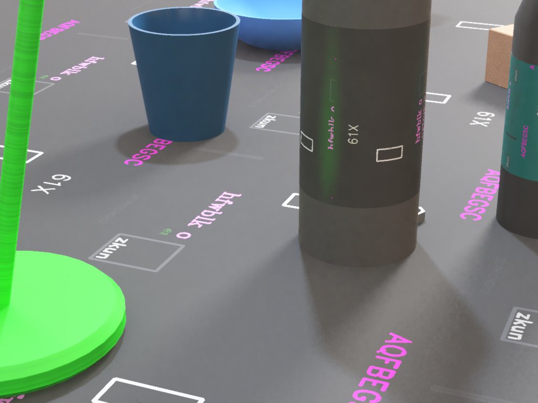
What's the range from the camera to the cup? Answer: 85cm.
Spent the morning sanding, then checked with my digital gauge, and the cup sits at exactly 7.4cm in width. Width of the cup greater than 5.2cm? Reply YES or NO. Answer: YES.
